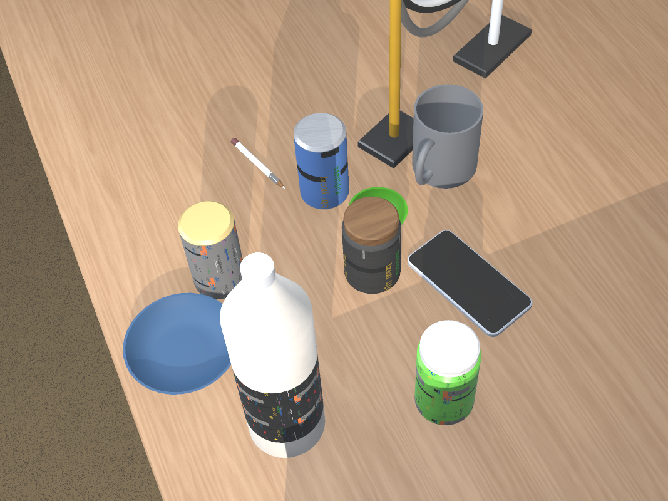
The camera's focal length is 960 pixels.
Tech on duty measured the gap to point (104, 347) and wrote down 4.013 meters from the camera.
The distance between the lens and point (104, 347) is 4.013 meters.
